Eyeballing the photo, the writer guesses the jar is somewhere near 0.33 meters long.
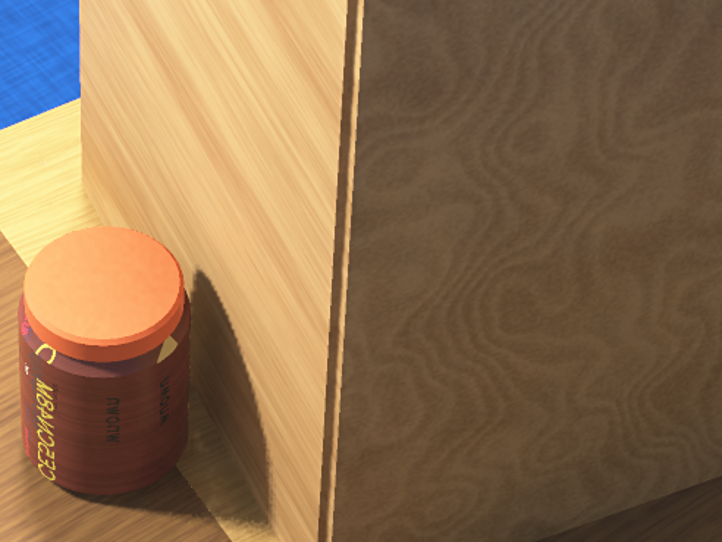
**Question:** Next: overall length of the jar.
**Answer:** 0.12 meters.

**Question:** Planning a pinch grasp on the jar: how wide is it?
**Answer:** 0.08 meters.

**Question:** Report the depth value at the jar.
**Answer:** 1.65 meters.

